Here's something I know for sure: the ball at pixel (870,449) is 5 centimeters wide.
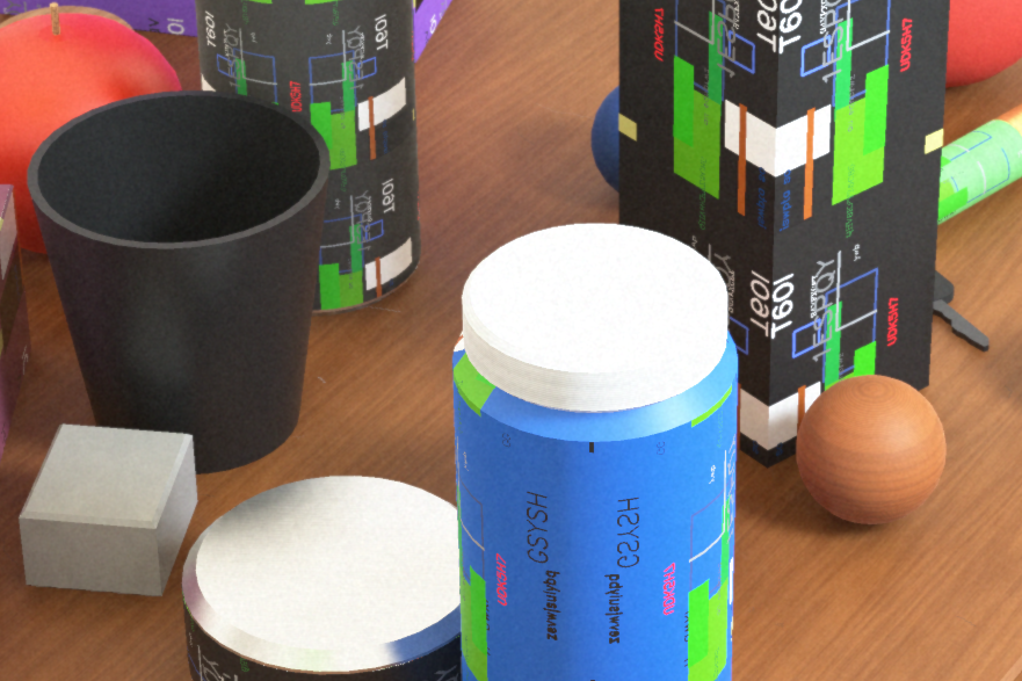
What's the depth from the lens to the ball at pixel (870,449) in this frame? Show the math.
Actual size ≈ 5.0 cm (given)
Edges: (801, 426), (941, 473)
Size in the image = √((941 - 801)² + (473 - 426)²) = 148 px
Focal length ≈ 3730 px
Distance from the camera = focal length × actual size / size in the image = 3730 × 5.0 / 148 = 126.0 cm
